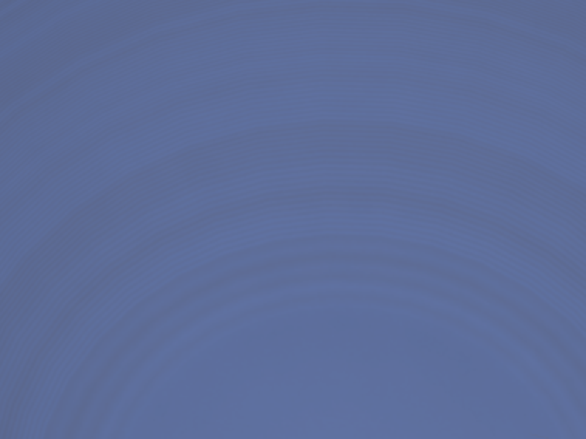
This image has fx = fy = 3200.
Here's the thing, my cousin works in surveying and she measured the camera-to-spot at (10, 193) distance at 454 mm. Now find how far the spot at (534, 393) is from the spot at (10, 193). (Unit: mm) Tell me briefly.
80 mm
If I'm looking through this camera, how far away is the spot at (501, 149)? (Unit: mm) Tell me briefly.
Depth: 465 mm.
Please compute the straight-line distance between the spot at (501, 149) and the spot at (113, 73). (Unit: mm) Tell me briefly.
Straight line: 58 mm.
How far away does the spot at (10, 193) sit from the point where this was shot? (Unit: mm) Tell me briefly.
454 mm.
